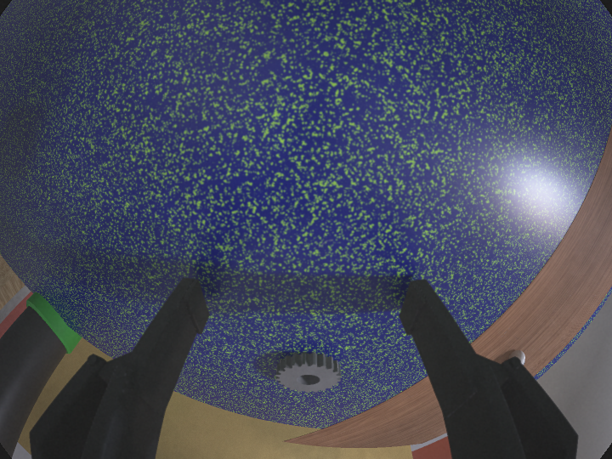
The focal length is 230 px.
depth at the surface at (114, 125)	7.1 cm.
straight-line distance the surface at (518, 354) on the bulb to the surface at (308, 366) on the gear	21.5 cm.
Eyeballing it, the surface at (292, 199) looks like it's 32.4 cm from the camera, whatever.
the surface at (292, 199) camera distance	8.7 cm.
